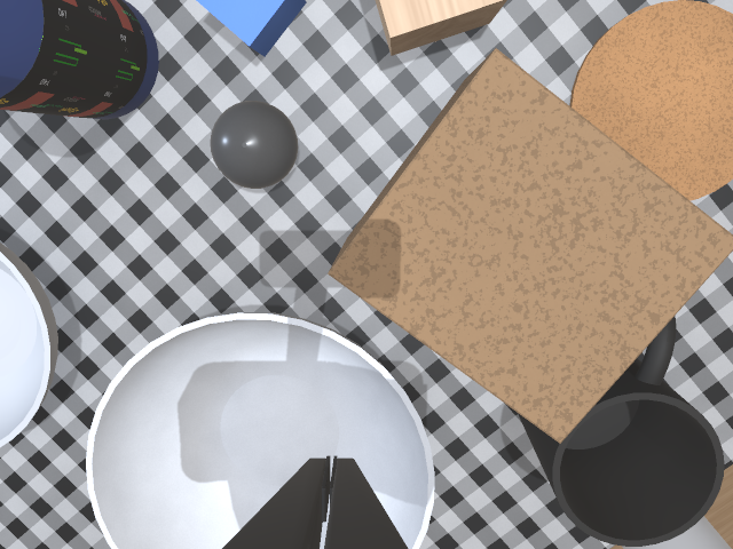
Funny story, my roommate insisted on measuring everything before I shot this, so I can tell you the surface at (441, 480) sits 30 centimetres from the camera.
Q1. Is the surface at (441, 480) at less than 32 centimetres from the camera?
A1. Yes

